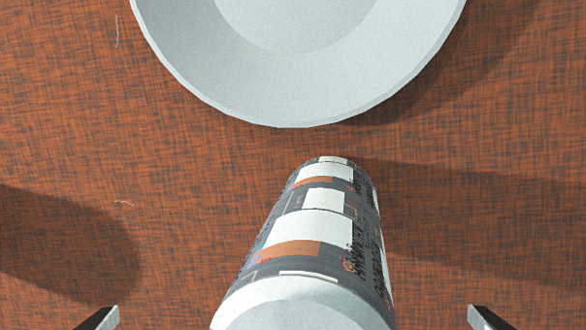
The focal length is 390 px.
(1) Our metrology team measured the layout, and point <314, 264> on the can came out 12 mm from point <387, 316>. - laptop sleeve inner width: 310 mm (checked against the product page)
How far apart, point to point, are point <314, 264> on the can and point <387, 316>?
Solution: 12 mm
